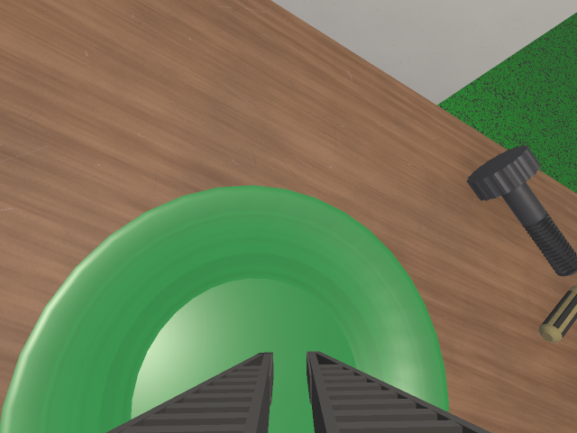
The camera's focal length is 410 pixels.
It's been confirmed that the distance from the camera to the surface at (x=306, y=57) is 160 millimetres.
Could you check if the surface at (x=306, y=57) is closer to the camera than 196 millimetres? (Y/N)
Y
